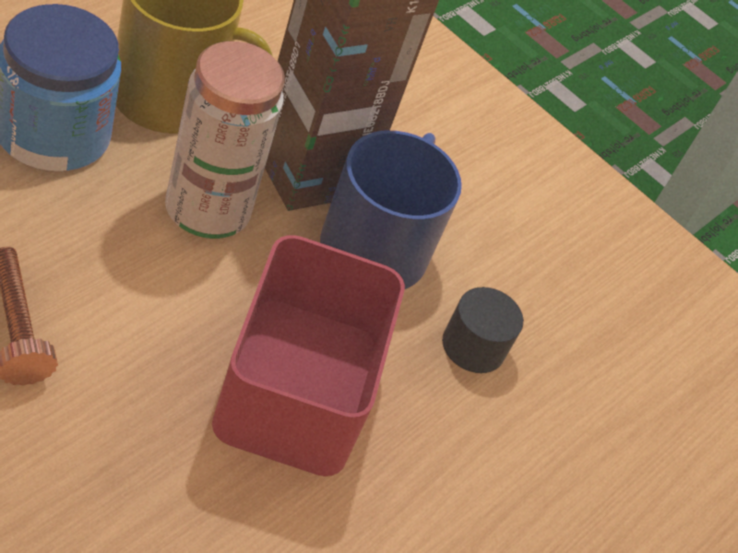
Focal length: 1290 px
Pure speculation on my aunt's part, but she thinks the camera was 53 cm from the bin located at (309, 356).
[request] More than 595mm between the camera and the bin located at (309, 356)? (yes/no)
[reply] yes
